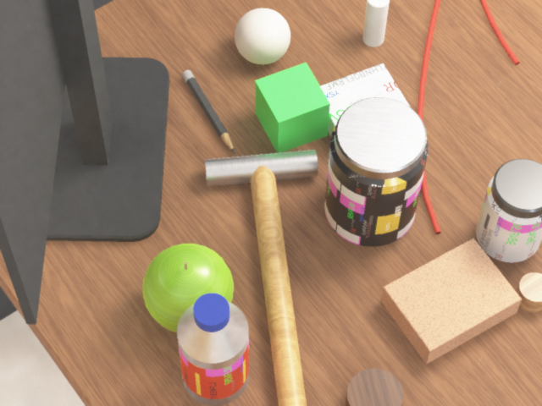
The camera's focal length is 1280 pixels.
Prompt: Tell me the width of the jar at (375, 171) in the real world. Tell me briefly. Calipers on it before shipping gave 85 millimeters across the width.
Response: That's given as 85 millimeters.

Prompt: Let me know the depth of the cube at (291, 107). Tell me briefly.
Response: The depth is 1245 millimeters.

